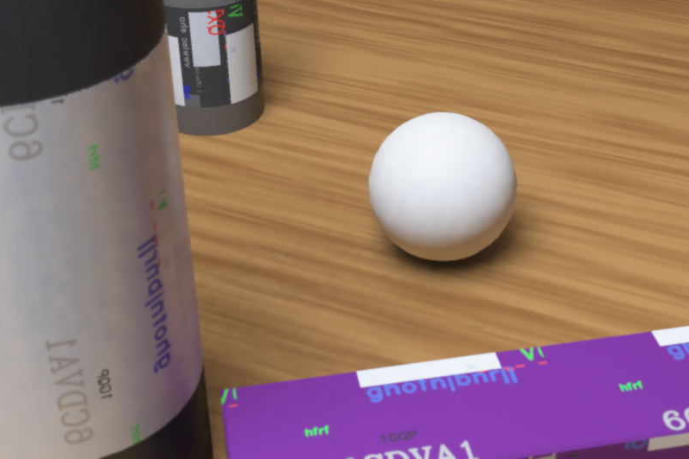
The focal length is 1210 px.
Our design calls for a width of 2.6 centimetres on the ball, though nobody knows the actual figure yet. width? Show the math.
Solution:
Depth ≈ 45.0 cm
Edge pixels: (369, 186), (516, 186)
Size in the image = 516 − 369 = 147 px
Actual size = depth × size in the image ÷ focal length = 45.0 × 147 ÷ 1210 = 5.5 cm
